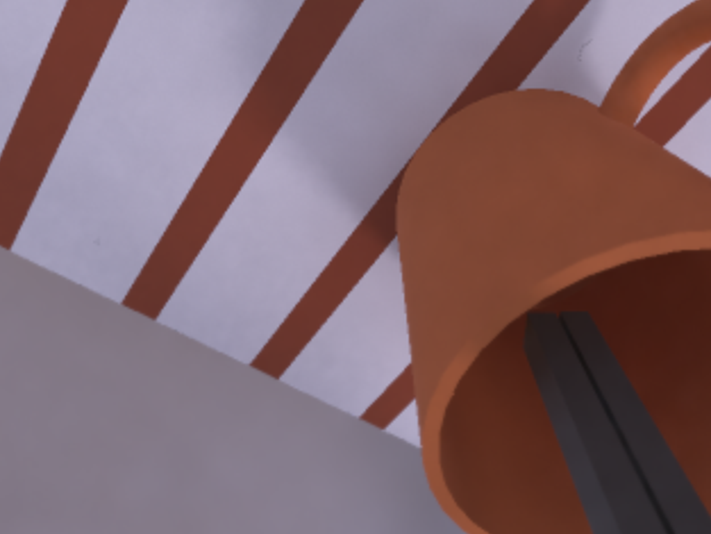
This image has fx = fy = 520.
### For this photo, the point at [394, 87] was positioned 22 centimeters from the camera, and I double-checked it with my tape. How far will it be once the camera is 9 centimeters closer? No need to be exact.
13 centimeters.

